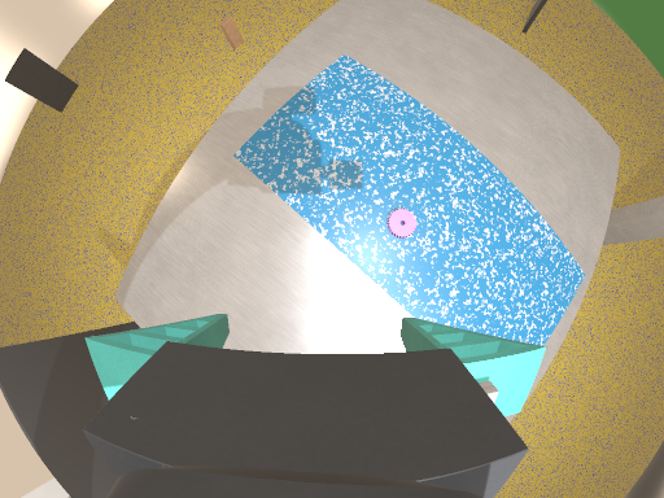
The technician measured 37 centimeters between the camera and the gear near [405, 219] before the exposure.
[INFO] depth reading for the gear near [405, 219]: 37 centimeters
